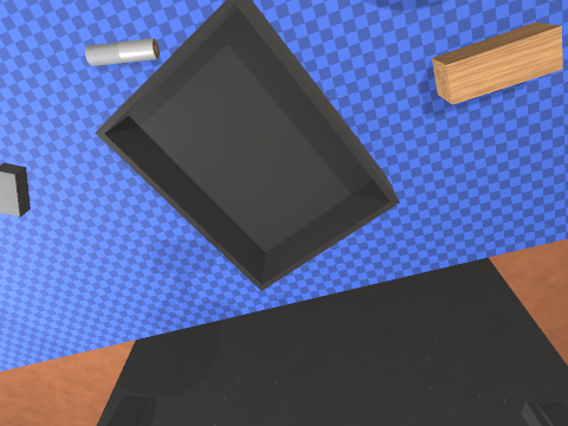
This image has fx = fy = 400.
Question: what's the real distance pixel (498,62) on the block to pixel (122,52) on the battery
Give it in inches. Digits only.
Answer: 13

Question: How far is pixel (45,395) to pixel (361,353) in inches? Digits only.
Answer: 64.3

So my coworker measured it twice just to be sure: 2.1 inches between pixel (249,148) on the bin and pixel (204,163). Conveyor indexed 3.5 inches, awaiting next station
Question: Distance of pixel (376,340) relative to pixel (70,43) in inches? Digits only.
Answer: 28.5

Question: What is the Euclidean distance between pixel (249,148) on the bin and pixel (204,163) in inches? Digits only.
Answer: 2.1

